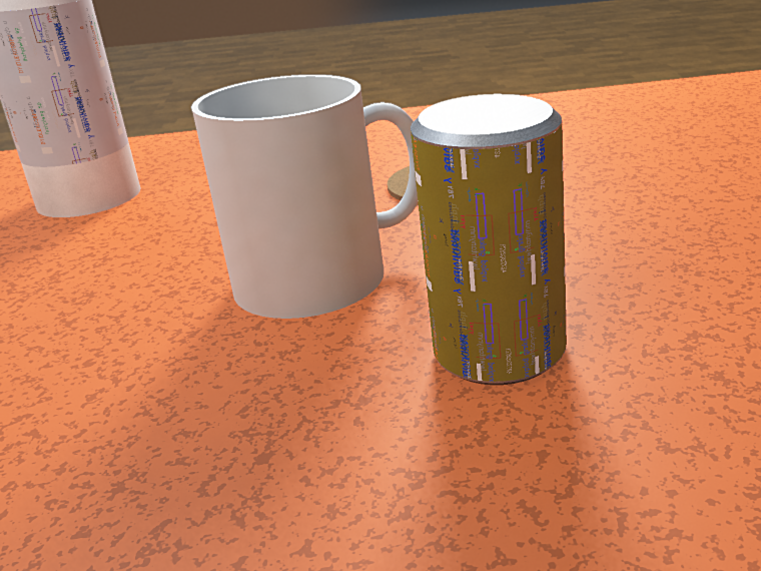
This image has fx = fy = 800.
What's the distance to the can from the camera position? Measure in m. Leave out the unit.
0.335
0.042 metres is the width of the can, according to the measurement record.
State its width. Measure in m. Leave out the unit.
0.042
